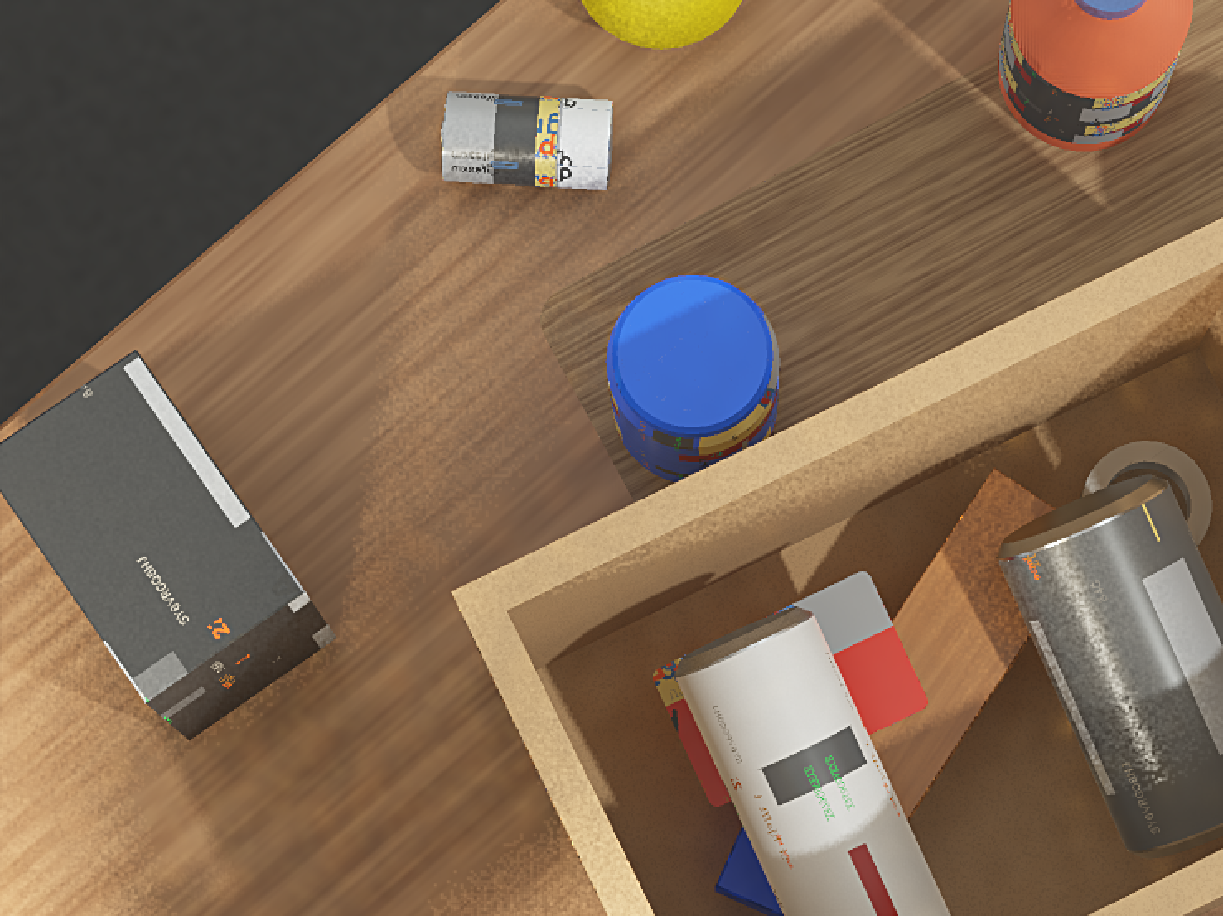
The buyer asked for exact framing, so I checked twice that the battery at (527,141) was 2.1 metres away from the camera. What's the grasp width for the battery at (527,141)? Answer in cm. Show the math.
Depth: about 210.0 cm (given)
Endpoints: (524, 183), (529, 96)
Span in the image = sqrt((529 - 524)^2 + (183 - 96)^2) = 87 px
Focal length: about 5740 px
Physical span = depth * span in the image / focal length = 210.0 * 87 / 5740 = 3.2 cm
